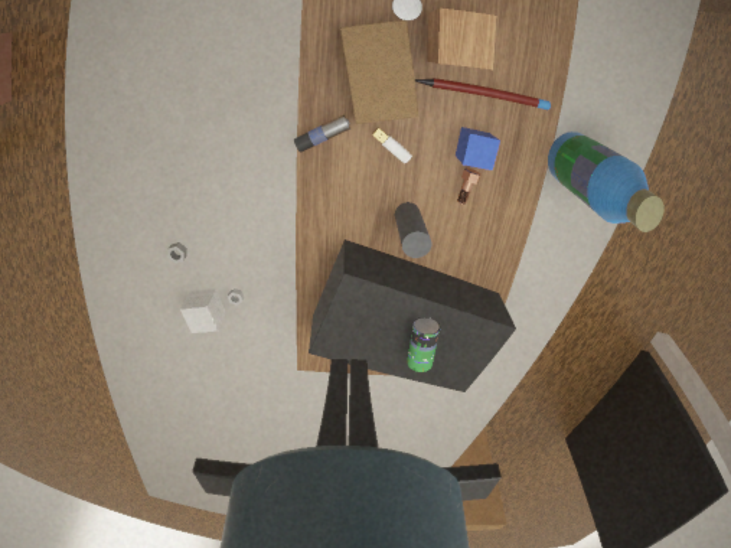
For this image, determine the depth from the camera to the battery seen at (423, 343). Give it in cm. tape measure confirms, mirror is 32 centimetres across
Around 35.5 centimetres
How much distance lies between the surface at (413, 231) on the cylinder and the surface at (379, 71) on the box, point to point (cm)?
Around 13.4 centimetres
